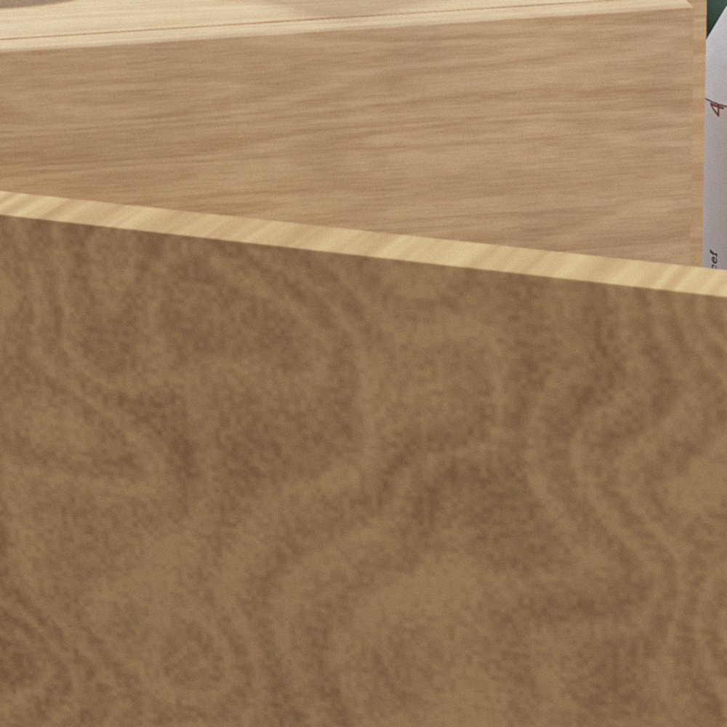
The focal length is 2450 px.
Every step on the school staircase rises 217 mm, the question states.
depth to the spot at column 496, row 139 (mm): 854
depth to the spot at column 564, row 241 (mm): 871
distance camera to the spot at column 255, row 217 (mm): 853
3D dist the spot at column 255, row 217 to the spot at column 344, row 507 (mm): 168
